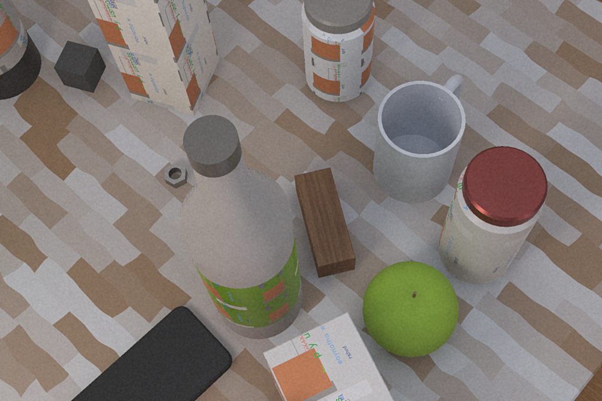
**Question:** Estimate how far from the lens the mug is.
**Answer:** About 0.761 m

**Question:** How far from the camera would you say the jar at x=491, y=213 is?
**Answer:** About 0.578 m

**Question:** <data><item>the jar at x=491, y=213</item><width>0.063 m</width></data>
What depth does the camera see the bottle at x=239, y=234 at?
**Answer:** About 0.509 m

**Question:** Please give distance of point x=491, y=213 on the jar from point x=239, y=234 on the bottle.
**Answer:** About 0.189 m

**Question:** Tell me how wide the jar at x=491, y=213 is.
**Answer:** 0.063 m

